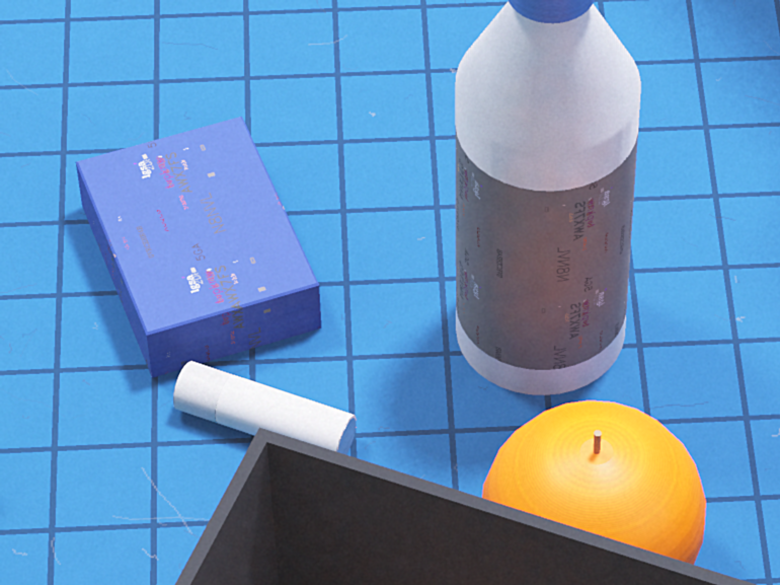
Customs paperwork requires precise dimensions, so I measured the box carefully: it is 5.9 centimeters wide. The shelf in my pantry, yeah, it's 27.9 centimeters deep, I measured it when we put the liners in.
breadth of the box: 5.9 centimeters
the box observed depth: 99.8 centimeters
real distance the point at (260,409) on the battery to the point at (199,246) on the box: 6.3 centimeters
